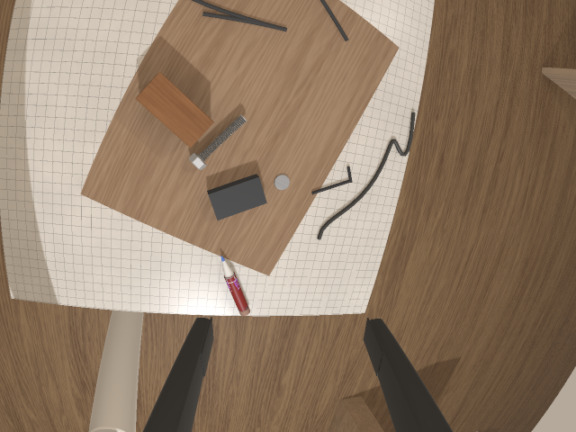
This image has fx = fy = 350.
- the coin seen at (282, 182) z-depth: 44 cm
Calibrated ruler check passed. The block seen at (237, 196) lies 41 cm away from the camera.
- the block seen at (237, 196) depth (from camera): 41 cm
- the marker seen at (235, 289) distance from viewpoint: 45 cm
